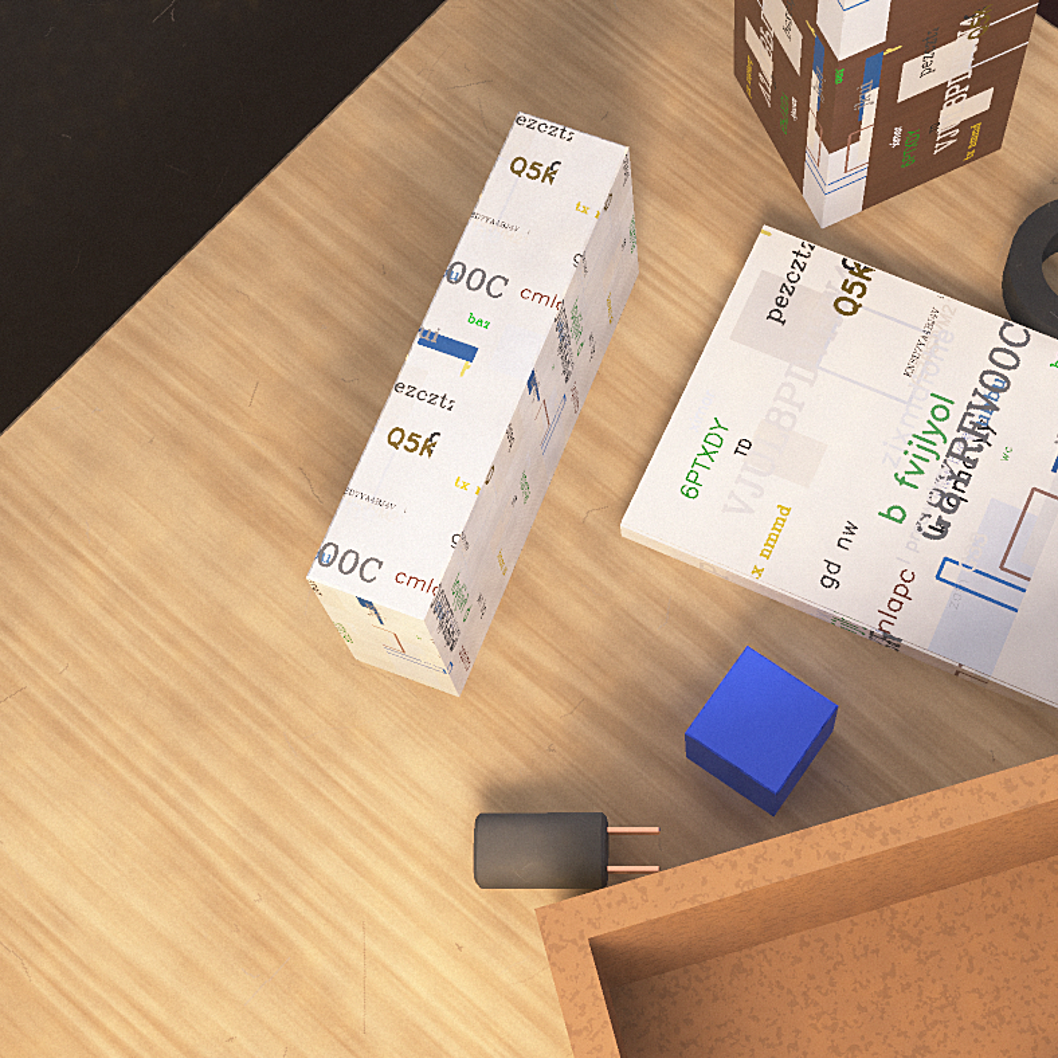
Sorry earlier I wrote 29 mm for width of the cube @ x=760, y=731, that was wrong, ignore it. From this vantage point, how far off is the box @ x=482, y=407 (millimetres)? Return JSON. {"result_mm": 640}
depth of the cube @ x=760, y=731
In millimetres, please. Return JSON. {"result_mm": 666}
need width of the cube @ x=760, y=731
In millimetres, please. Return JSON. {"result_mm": 38}
